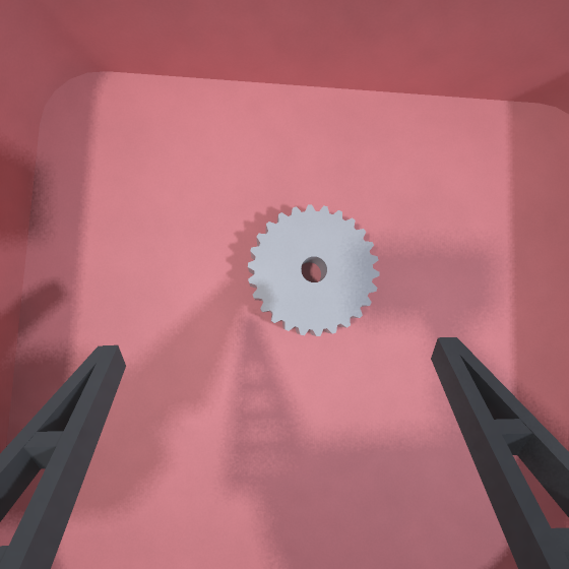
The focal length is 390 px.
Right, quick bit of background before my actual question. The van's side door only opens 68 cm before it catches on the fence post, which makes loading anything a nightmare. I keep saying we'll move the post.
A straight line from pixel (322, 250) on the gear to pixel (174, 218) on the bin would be 7 cm long.
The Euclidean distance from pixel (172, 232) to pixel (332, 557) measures 17 cm.
